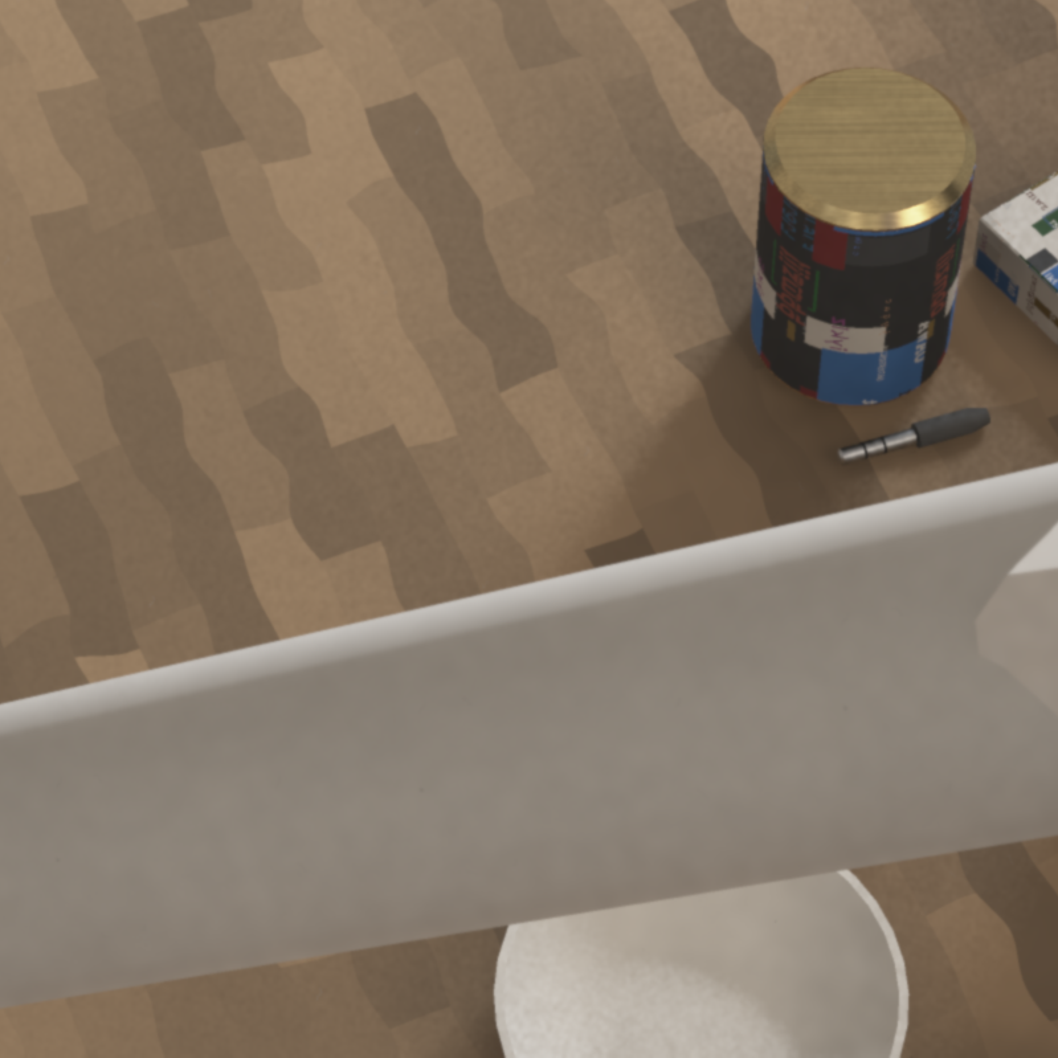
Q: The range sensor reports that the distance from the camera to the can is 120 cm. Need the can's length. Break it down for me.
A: Depth: about 120.0 cm (as stated)
Endpoints: (851, 405), (875, 68)
Apparent size = sqrt((875 - 851)^2 + (405 - 68)^2) = 338 px
Focal length: about 3540 px
Real size = depth * apparent size / focal length = 120.0 * 338 / 3540 = 11.5 cm
